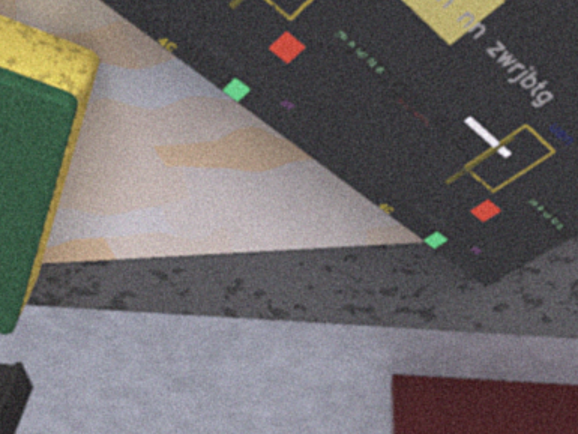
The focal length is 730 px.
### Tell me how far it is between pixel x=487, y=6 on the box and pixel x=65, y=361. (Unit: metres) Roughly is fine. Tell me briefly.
~1.96 m

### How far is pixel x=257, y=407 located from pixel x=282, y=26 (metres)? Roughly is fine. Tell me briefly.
Somewhere around 1.99 m.

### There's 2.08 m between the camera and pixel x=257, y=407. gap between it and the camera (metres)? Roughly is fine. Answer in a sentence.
That's given as 2.08 m.

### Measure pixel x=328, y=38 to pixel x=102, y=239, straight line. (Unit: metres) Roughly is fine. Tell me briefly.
0.13 m

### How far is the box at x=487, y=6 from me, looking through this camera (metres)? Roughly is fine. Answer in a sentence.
It's 0.17 m away.

